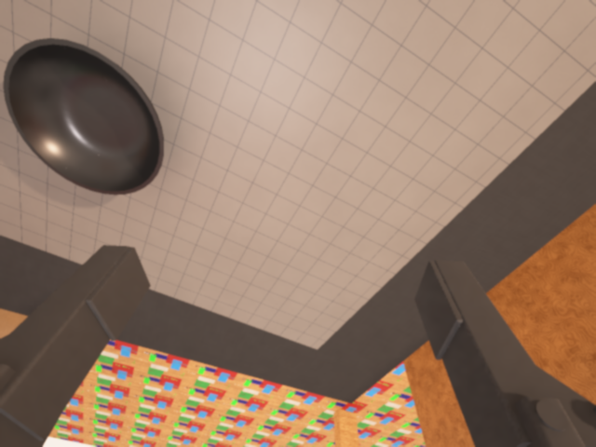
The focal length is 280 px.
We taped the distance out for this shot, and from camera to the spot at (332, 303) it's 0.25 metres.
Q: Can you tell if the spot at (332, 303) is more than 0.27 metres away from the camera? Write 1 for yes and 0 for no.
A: 0
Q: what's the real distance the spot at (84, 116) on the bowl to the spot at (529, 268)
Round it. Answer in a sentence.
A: Measured point to point, the spot at (84, 116) on the bowl and the spot at (529, 268) are 0.43 metres apart.
